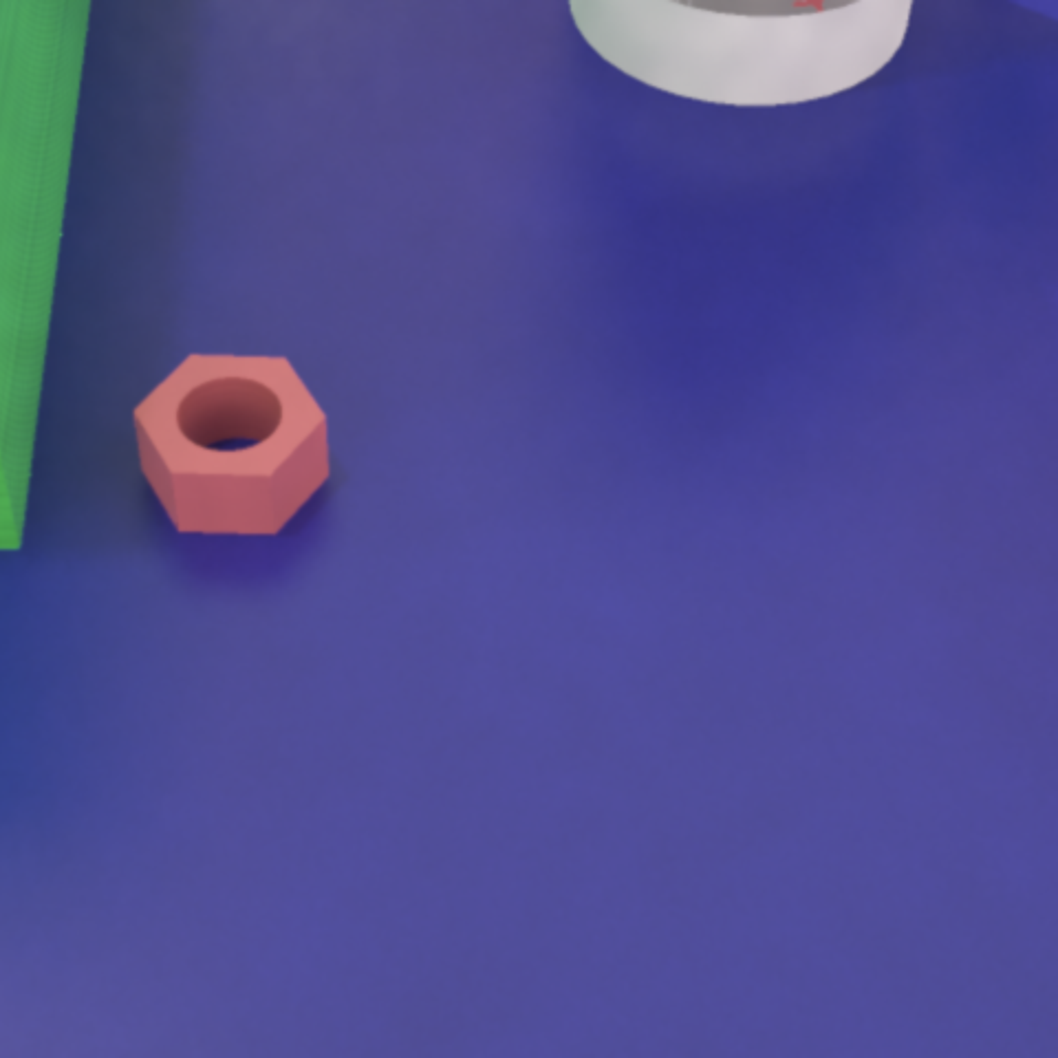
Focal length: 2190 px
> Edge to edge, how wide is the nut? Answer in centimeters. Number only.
2.1
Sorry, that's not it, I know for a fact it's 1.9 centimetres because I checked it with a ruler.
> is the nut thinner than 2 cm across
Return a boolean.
True
